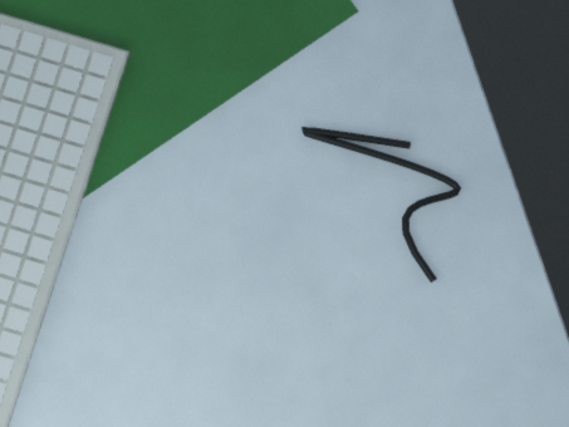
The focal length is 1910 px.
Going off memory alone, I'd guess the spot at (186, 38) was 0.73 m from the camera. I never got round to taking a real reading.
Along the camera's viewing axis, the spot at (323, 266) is 1.48 m out.
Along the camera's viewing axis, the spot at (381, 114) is 1.5 m out.
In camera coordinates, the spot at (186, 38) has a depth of 1.51 m.
